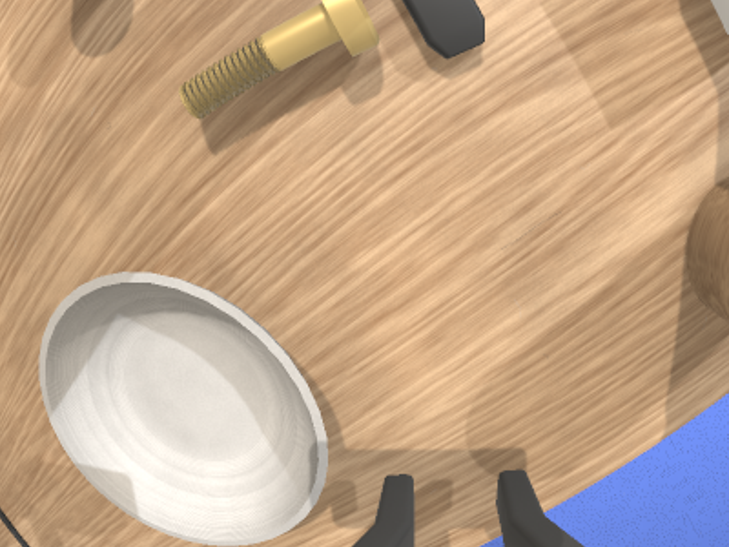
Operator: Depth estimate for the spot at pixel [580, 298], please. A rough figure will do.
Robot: 0.14 meters
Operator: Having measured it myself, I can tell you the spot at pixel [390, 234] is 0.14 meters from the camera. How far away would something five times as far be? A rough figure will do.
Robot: 0.7 meters
